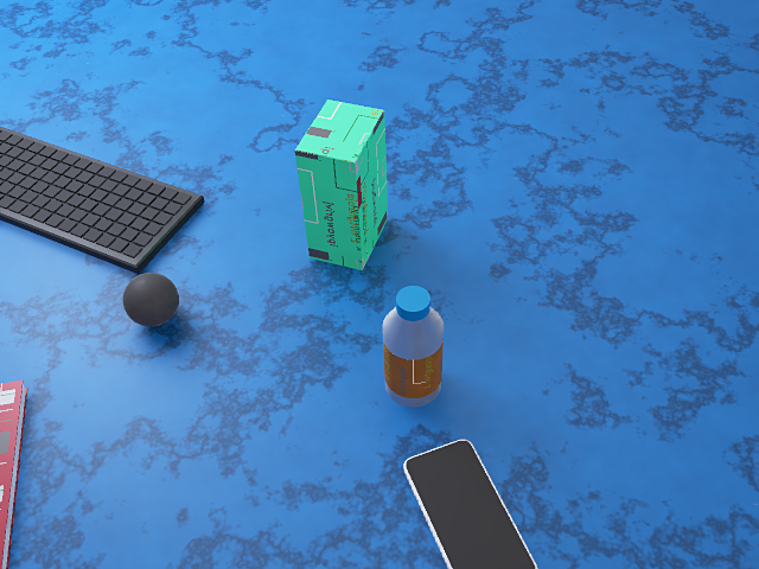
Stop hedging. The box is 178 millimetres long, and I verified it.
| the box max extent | 178 millimetres |
